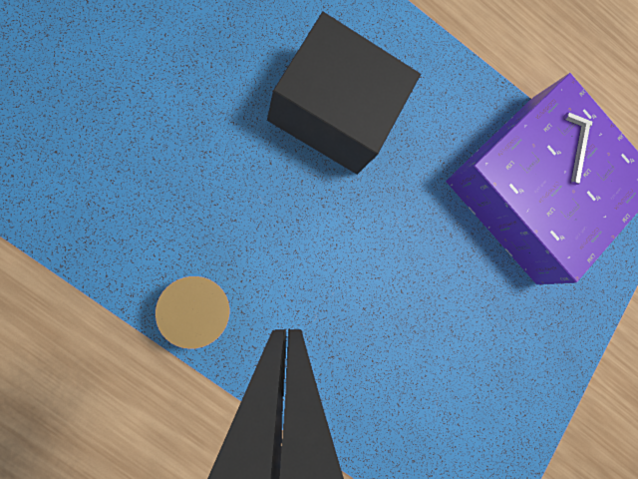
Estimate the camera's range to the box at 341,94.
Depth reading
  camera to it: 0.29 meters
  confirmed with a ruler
0.29 meters
